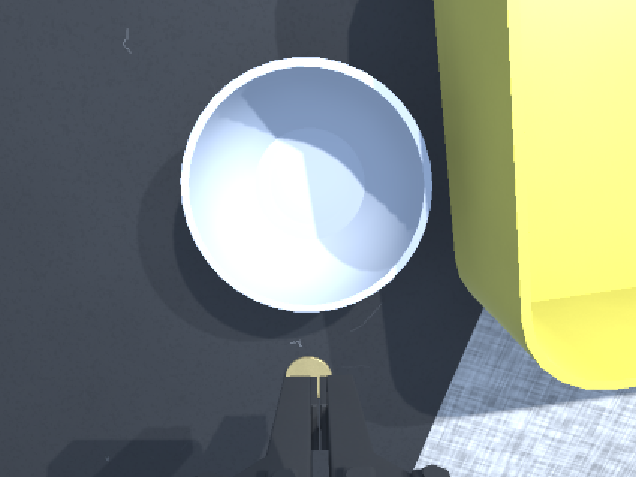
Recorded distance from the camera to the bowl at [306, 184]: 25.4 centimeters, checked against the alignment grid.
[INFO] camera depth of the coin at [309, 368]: 27.8 centimeters.
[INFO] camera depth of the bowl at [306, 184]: 25.4 centimeters.
